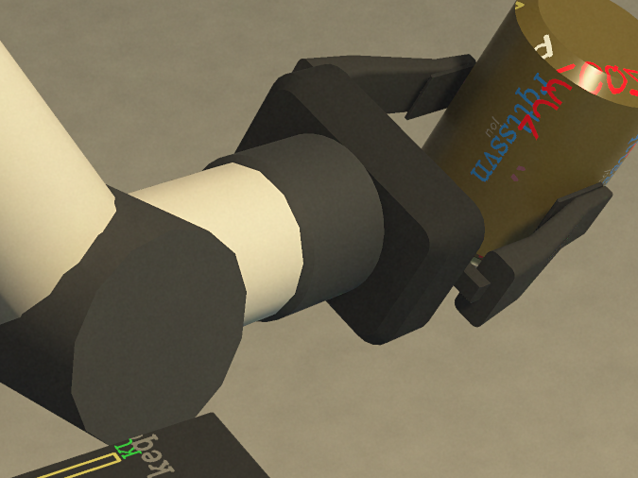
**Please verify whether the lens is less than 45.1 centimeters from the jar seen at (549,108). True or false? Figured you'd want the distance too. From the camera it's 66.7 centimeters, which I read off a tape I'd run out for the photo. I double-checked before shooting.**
False

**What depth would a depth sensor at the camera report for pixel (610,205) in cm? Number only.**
221.6

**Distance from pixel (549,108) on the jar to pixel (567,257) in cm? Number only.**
146.4

